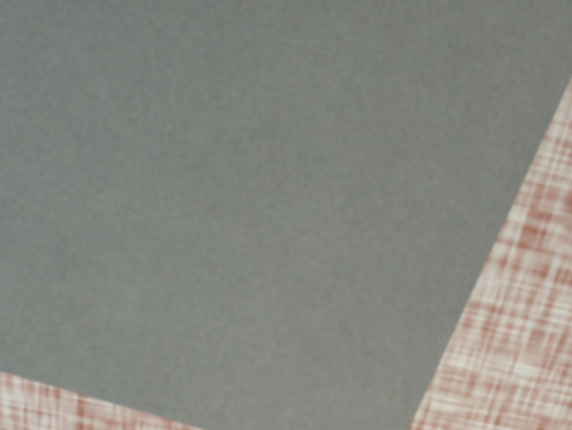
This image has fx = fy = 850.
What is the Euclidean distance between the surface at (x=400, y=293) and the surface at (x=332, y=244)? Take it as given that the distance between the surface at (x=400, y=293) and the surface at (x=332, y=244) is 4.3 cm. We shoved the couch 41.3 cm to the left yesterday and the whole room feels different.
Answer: 4.3 cm
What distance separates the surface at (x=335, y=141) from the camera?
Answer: around 39.6 cm
